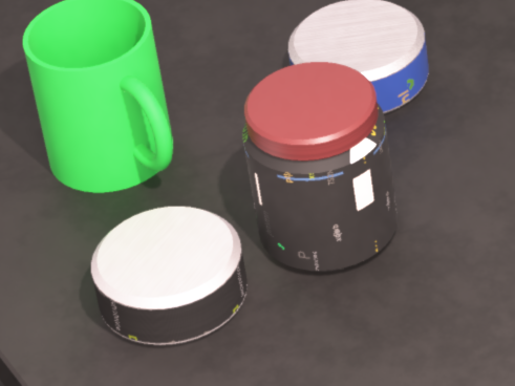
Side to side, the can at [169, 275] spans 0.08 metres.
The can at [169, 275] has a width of 0.08 metres.
